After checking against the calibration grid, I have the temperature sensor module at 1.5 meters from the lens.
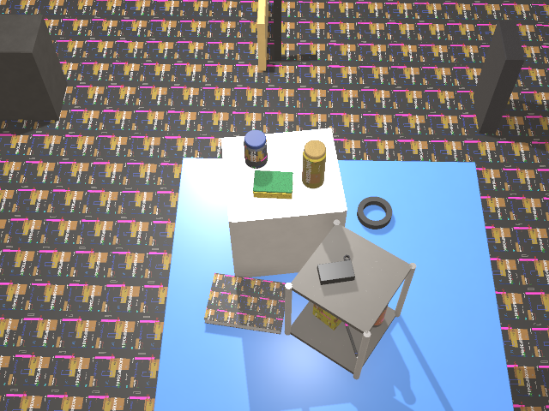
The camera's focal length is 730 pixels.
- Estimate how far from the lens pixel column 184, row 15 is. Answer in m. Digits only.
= 3.9
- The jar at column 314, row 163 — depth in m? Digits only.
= 1.9
